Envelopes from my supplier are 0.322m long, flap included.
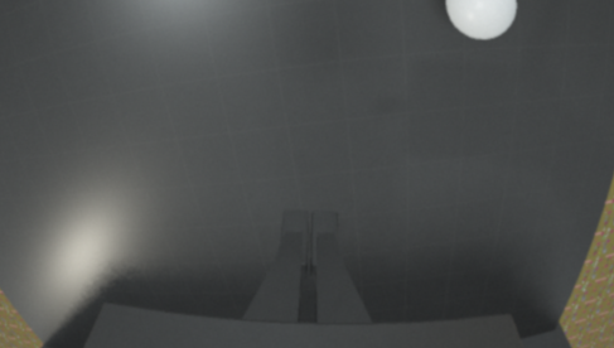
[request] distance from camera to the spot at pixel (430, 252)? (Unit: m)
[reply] Approx. 0.347 m.
